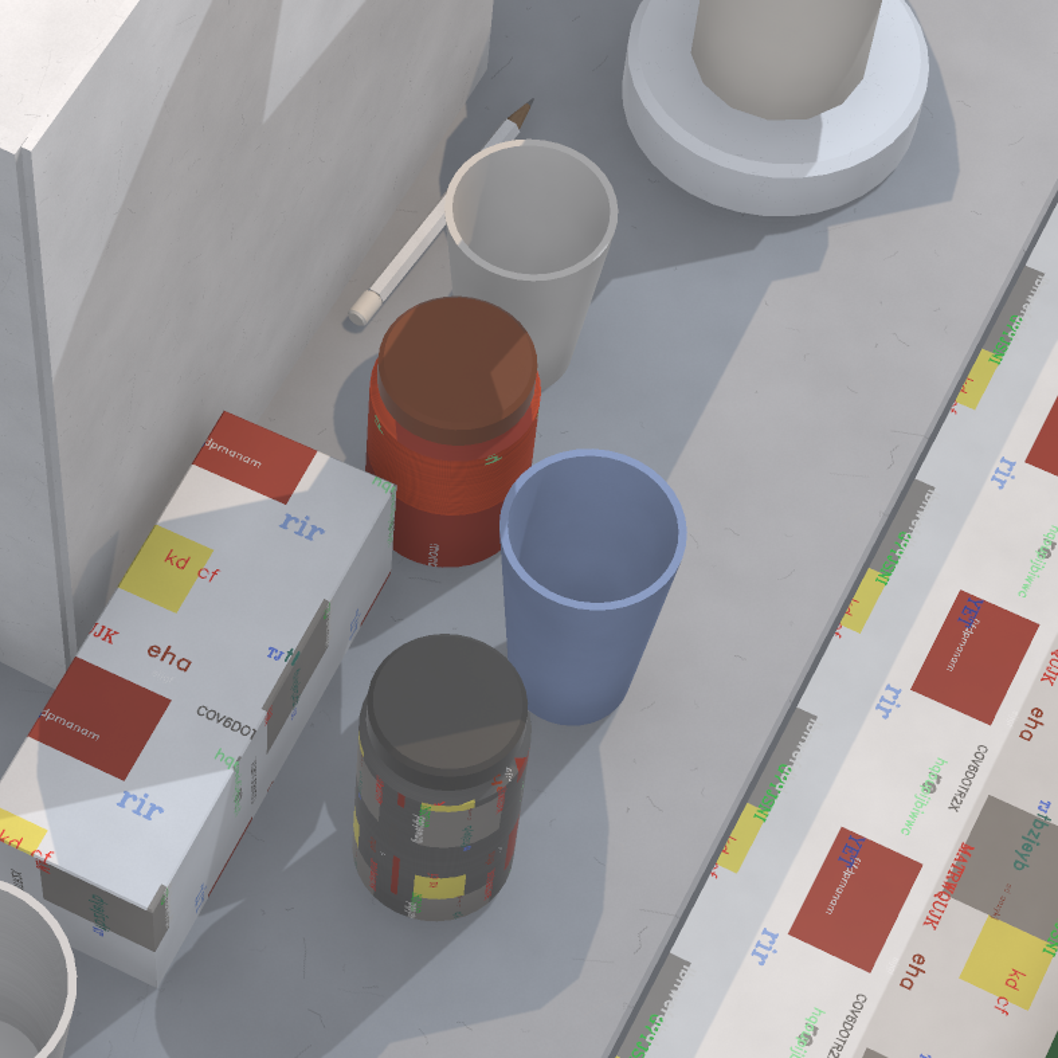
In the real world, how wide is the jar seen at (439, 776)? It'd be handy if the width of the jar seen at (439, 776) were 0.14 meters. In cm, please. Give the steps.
Distance from the camera ≈ 123.5 cm
Endpoints: (356, 772), (523, 782)
Apparent size = √((523 - 356)² + (782 - 772)²) = 167 px
Focal length ≈ 3550 px
Actual size = distance from the camera · apparent size / focal length = 123.5 · 167 / 3550 = 5.8 cm
